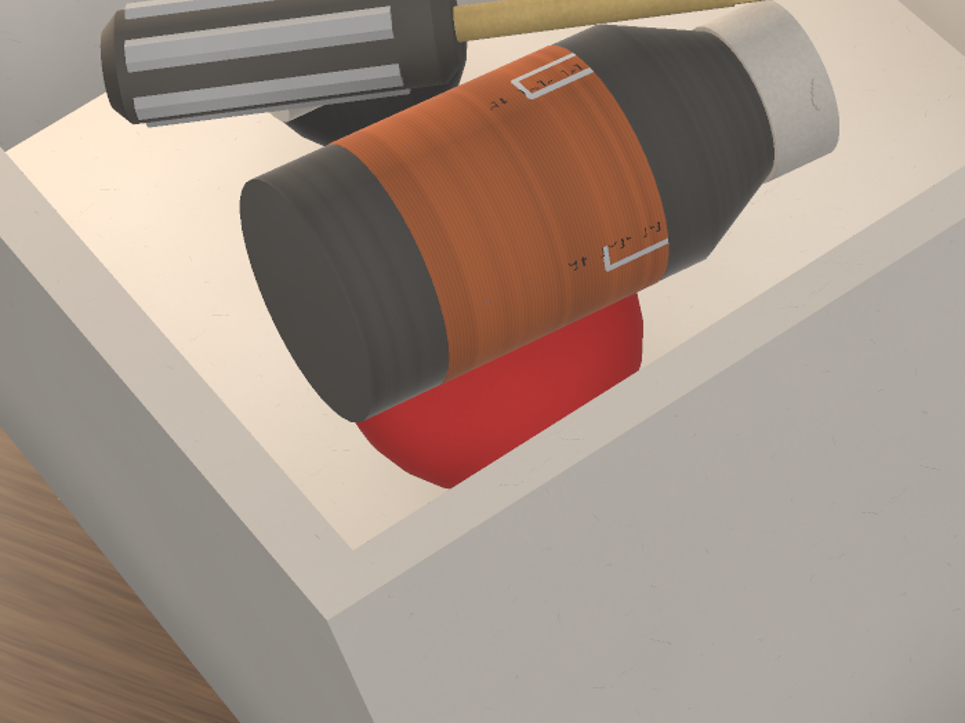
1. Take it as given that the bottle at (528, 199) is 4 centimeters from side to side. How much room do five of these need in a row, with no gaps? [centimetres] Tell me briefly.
That would be 20 centimeters.
